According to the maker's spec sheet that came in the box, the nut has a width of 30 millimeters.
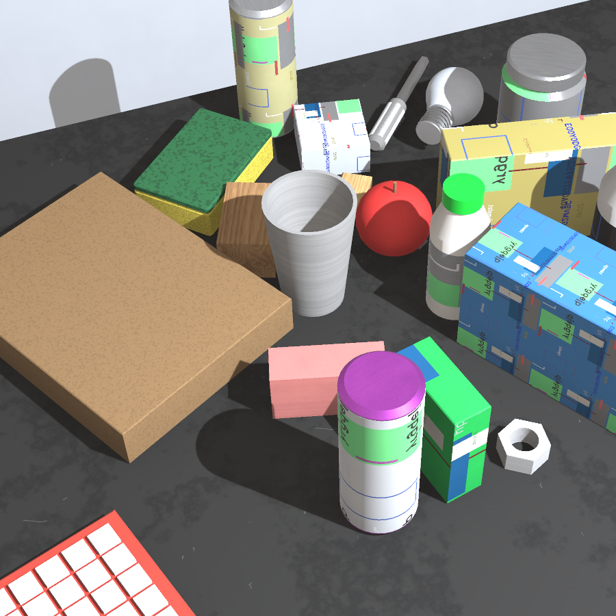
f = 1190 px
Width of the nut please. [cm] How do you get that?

True size = 3.0 cm (your figure)
There's nothing to calculate: the width is 3.0 cm.
